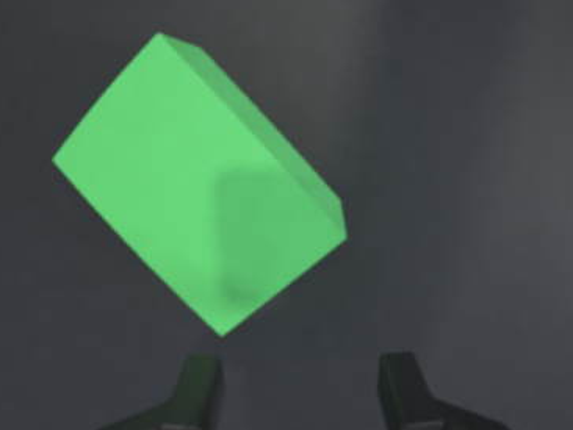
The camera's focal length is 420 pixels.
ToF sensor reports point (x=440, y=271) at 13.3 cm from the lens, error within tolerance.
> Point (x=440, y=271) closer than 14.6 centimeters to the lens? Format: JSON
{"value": true}
